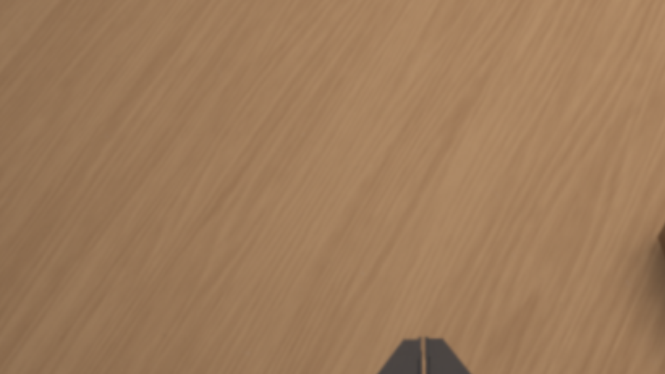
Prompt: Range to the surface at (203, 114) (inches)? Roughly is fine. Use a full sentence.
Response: The distance between the lens and the surface at (203, 114) is 15 in.

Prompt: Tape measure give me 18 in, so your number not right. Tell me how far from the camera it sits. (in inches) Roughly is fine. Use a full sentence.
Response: The surface at (203, 114) has a depth from the camera of 18 in.

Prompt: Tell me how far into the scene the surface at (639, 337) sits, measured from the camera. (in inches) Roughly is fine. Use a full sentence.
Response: The surface at (639, 337) has a depth from the camera of 12 in.

